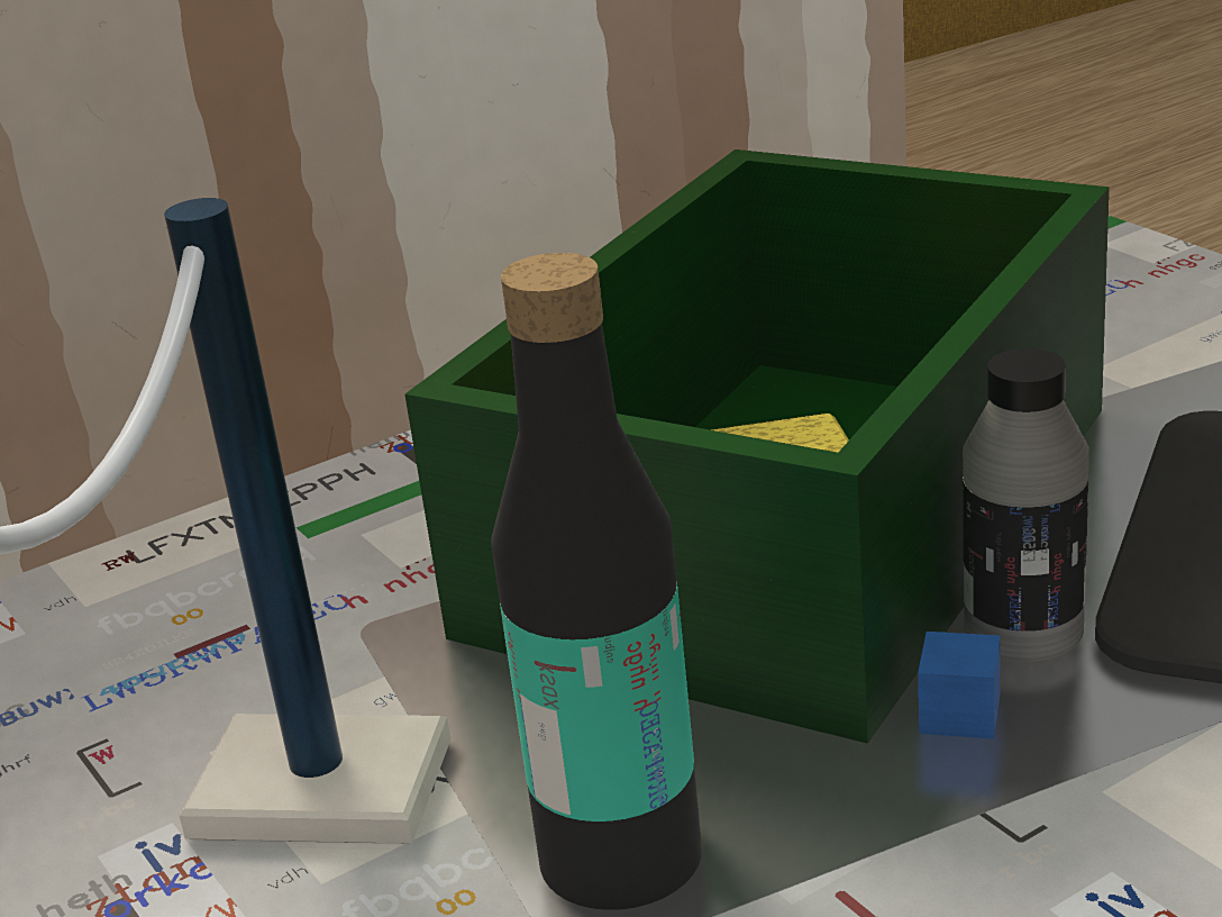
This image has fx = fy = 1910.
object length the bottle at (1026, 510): 13 cm
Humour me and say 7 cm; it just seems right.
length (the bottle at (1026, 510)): 13 cm
